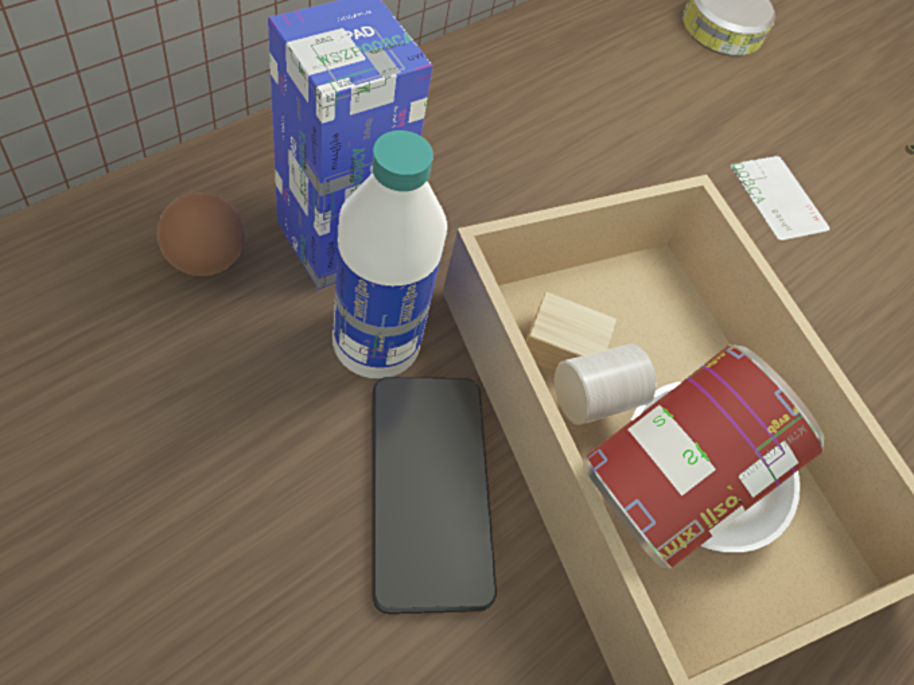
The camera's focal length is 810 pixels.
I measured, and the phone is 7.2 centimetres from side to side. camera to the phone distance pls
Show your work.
Real span = 7.2 cm (from the question)
Edge pixels: (372, 495), (487, 495)
Apparent span = 487 − 372 = 115 px
Distance from the camera = focal length × real span ÷ apparent span = 810 × 7.2 ÷ 115 = 50.7 cm
